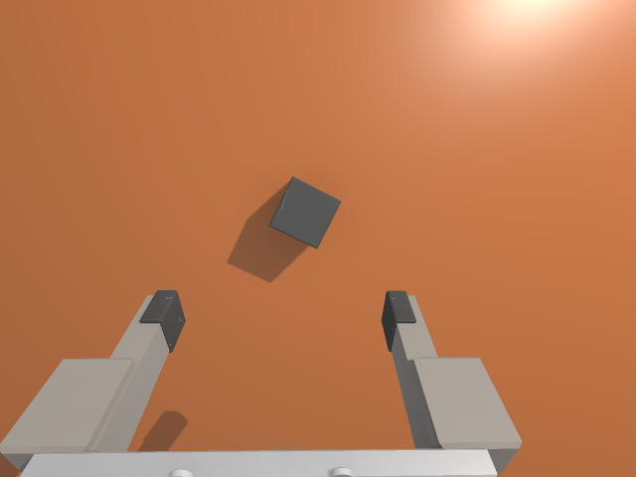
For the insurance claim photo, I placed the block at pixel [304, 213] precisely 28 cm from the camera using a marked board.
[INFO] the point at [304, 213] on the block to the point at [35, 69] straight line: 27 cm.
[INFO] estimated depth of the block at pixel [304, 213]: 28 cm.
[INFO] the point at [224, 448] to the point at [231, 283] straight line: 19 cm.
